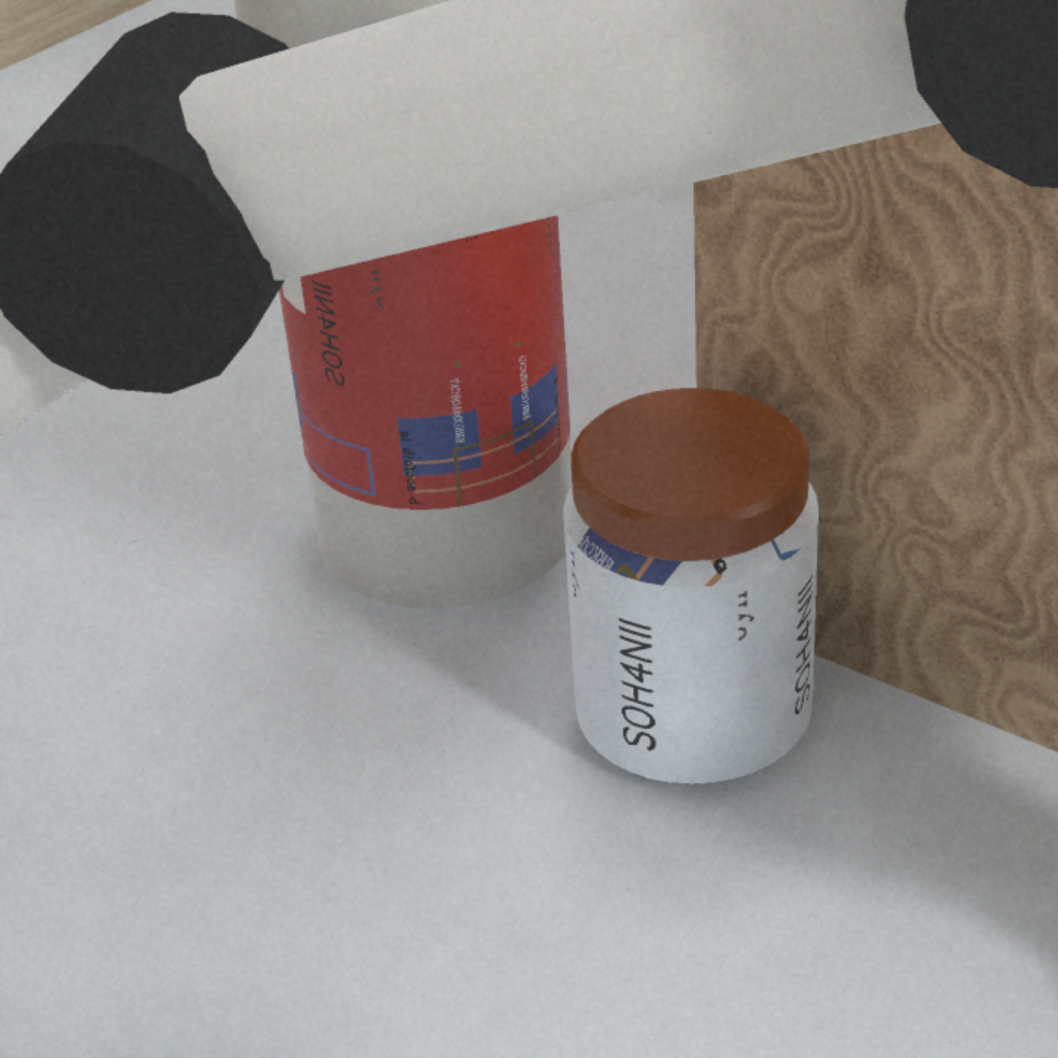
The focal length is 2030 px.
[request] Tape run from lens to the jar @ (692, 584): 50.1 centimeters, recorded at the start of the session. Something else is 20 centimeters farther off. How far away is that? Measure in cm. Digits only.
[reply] 70.1
